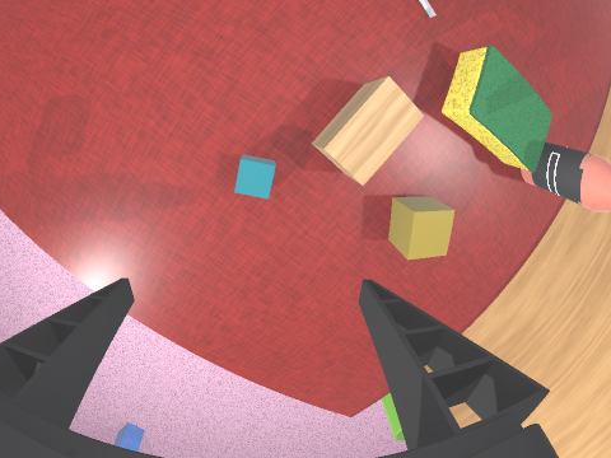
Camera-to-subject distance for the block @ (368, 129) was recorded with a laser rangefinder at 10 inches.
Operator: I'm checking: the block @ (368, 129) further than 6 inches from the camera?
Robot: Yes.
